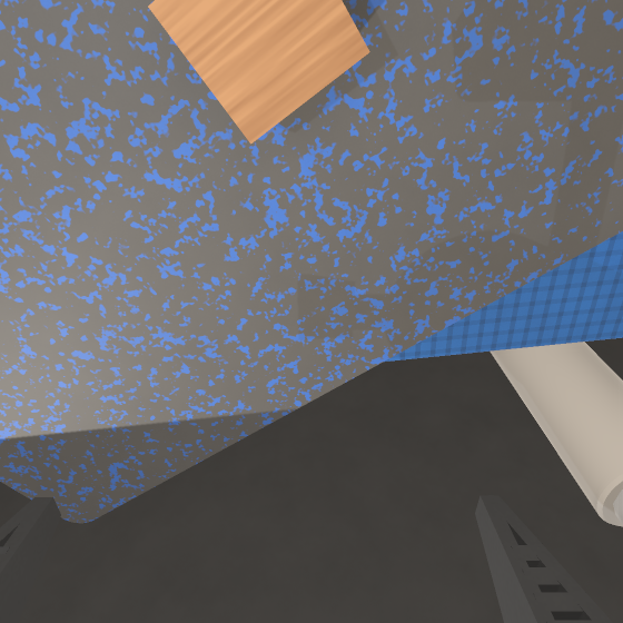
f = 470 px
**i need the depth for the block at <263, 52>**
165 mm

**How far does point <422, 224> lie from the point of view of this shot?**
262 mm

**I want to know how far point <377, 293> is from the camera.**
284 mm

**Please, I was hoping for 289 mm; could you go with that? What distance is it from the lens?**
284 mm

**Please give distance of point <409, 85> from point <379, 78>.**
15 mm

